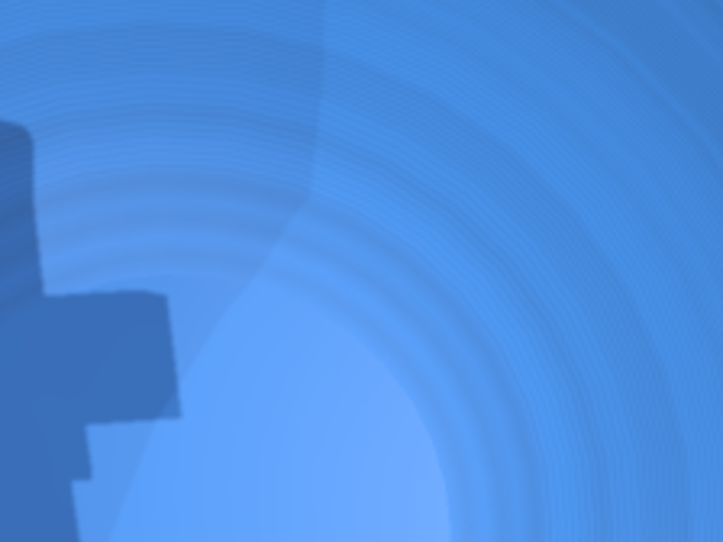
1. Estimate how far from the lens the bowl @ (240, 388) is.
16.2 cm
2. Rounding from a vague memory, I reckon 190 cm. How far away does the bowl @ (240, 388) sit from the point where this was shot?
16.2 cm
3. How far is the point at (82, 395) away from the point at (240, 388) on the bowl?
2.1 cm
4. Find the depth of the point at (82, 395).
16 cm
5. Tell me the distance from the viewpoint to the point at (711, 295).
15.1 cm
